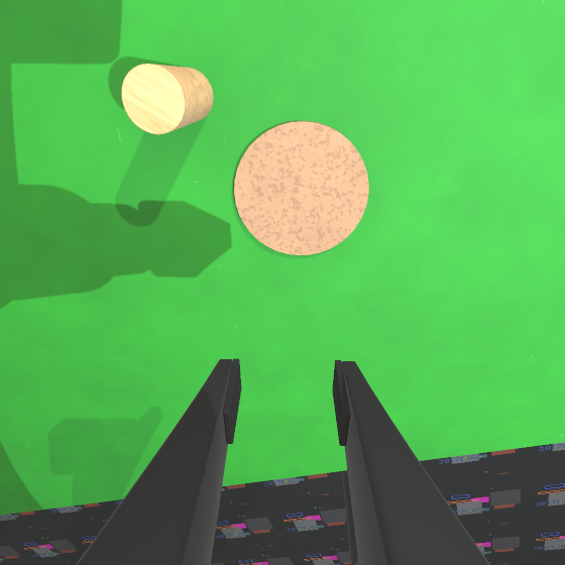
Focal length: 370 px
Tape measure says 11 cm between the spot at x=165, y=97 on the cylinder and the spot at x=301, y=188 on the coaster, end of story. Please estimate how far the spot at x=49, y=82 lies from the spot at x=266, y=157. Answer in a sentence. It comes to 15 cm.
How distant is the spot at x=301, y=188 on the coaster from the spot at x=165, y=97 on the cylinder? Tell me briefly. Straight line: 11 cm.
